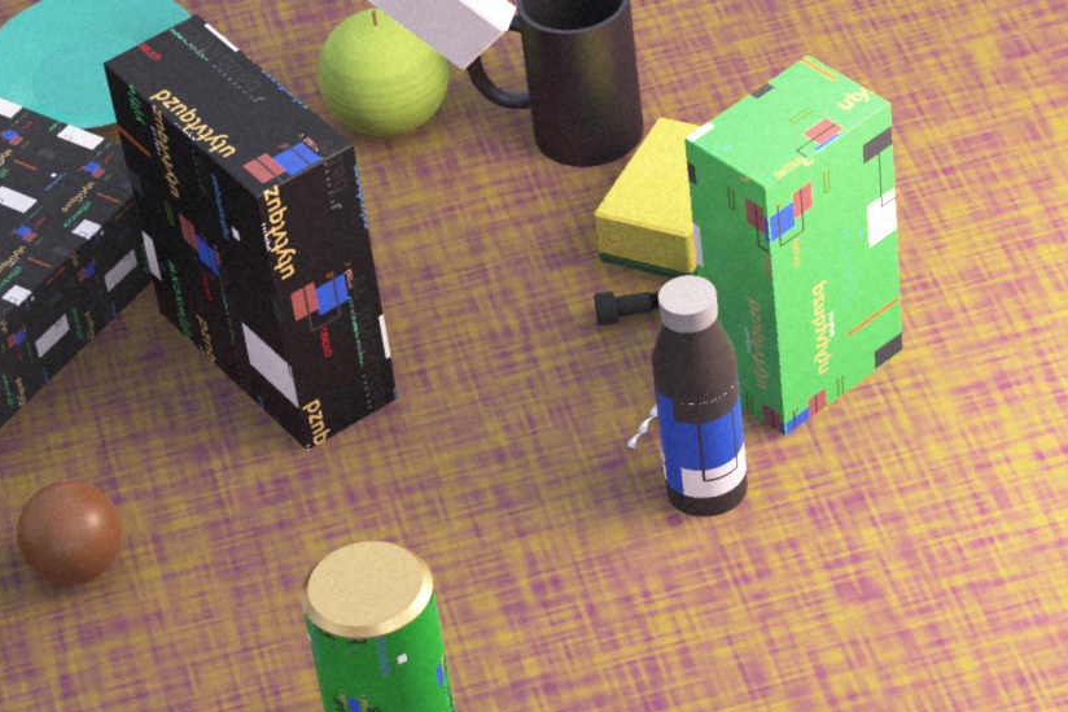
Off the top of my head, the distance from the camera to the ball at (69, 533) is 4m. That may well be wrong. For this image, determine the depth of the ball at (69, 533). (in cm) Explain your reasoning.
Real size ~ 5.6 cm
Edge pixels: (17, 533), (121, 533)
Size in pixels = 121 - 17 = 104 px
Focal length ~ 3940 px
Distance = focal length * real size / size in pixels = 3940 * 5.6 / 104 = 212.2 cm
